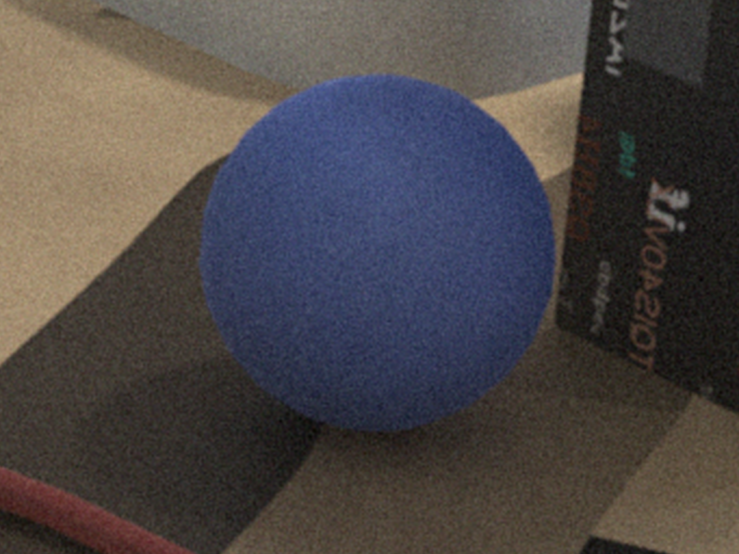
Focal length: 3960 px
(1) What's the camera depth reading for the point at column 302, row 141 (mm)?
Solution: About 612 mm.
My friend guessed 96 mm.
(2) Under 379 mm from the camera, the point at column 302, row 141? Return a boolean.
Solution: False
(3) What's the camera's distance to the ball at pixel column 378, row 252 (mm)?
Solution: The ball at pixel column 378, row 252 sits about 603 mm away.
